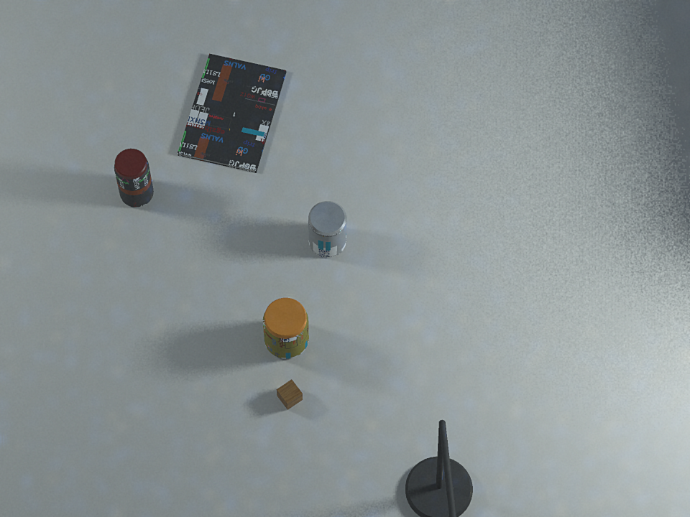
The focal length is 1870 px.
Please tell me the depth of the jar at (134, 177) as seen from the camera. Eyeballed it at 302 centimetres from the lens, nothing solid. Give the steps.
Physical size ≈ 6.7 cm
Edge pixels: (116, 181), (150, 174)
Size in pixels = √((150 − 116)² + (181 − 174)²) = 35 px
Distance from the camera = focal length × physical size ÷ size in pixels = 1870 × 6.7 ÷ 35 = 358.0 cm
